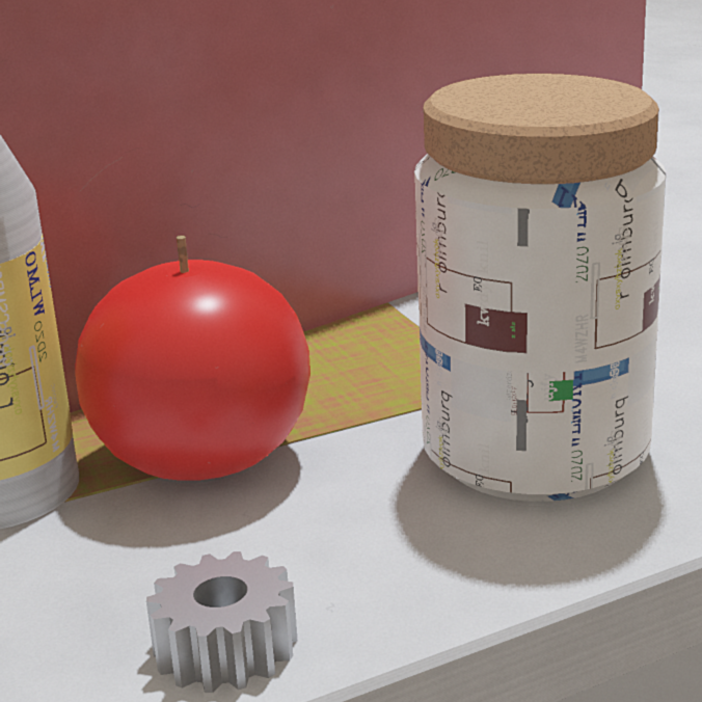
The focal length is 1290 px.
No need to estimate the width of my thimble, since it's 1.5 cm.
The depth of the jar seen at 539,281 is 33.7 cm.
